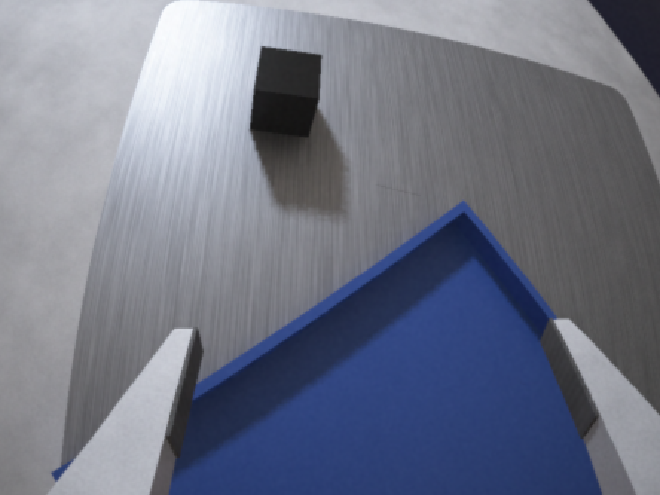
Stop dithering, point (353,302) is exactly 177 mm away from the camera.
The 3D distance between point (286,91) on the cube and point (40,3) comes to 173 mm.
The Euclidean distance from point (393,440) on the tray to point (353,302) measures 54 mm.
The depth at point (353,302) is 177 mm.
